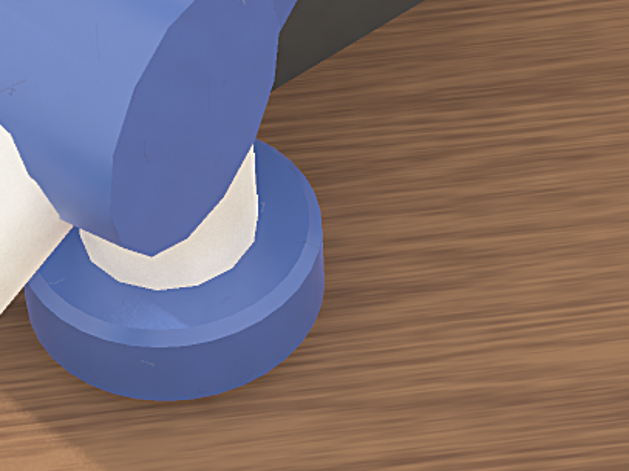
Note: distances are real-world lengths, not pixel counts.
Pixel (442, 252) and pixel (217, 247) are 9.6 cm apart.
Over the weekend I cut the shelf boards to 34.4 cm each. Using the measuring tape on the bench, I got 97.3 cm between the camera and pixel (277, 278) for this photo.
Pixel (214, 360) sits 96.9 cm from the camera.
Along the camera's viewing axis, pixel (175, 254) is 96 cm out.
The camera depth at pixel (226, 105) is 77 cm.
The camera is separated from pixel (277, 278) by 97.3 cm.
